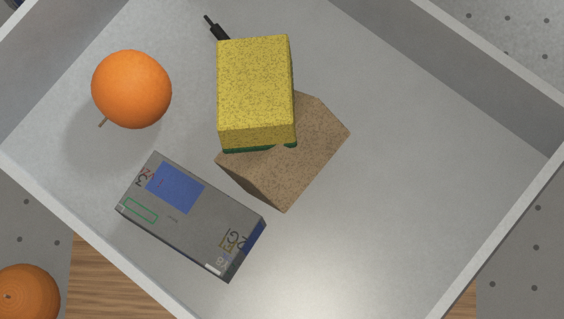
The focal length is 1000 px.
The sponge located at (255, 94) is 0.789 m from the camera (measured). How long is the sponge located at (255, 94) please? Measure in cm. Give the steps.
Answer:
Depth ≈ 78.9 cm (as stated)
Opposite edges: (251, 37), (257, 150)
Apparent size = sqrt((257 - 251)^2 + (150 - 37)^2) = 113 px
Actual size = depth * apparent size / focal length = 78.9 * 113 / 1000 = 8.9 cm
